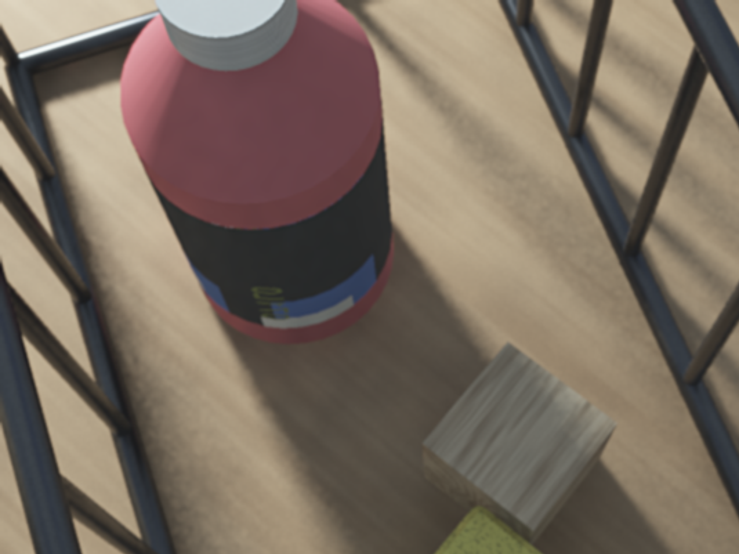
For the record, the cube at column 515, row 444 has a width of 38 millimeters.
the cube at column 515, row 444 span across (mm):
38
